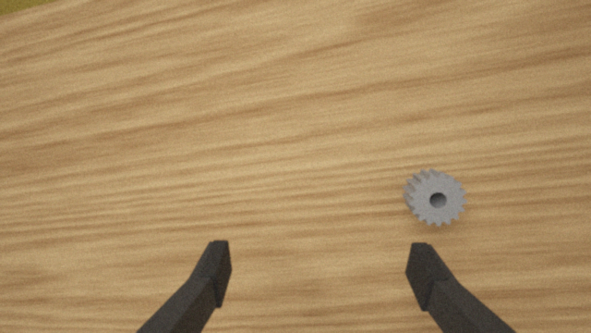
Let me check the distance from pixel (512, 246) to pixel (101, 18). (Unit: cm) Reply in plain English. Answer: In the real scene, pixel (512, 246) and pixel (101, 18) are separated by 30.5 centimetres, point to point.
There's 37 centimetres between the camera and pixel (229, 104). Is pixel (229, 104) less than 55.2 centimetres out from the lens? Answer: yep
